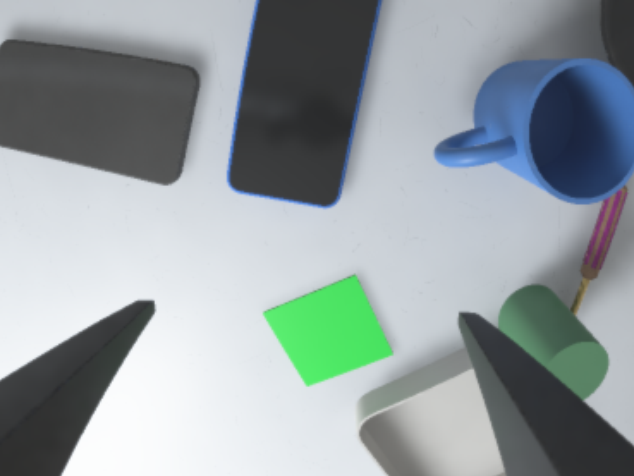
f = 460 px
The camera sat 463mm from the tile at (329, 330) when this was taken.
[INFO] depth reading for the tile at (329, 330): 463mm
